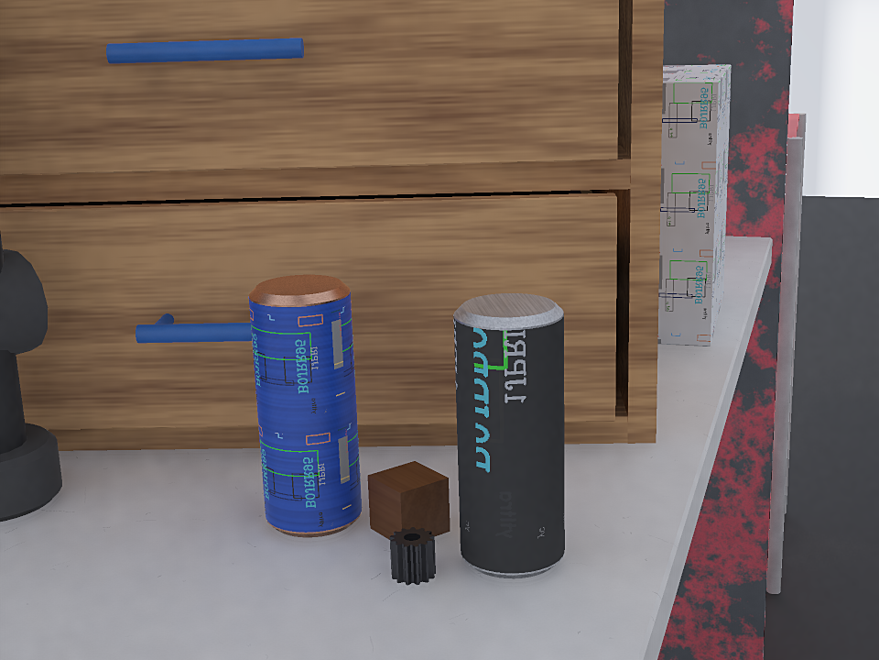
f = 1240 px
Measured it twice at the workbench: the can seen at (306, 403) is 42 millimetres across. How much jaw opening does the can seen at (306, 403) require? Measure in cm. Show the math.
Real size = 4.2 cm (your figure)
Answer: 4.2 cm
